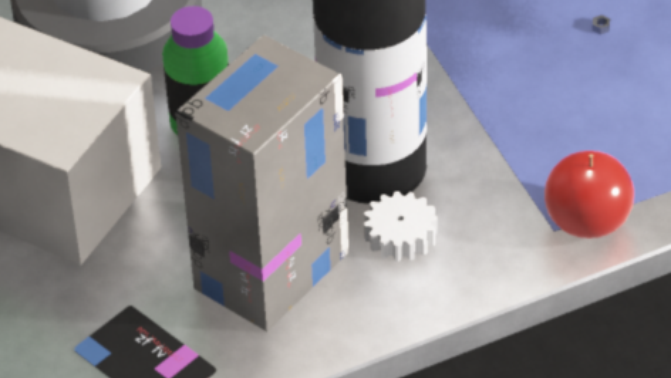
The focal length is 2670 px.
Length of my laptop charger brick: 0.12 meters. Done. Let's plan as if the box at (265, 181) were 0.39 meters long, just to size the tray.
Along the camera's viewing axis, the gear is 1.85 meters out.
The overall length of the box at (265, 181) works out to 0.2 meters.
